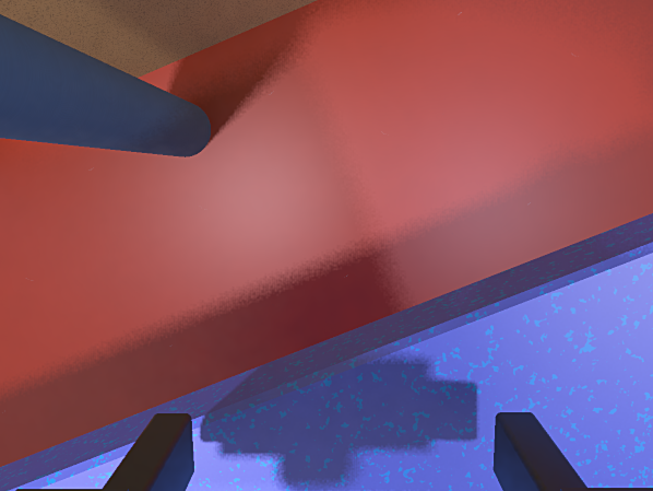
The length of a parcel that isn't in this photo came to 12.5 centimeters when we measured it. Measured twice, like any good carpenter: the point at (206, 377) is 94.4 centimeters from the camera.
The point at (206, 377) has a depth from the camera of 94.4 centimeters.
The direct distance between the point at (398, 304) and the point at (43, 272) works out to 59.2 centimeters.
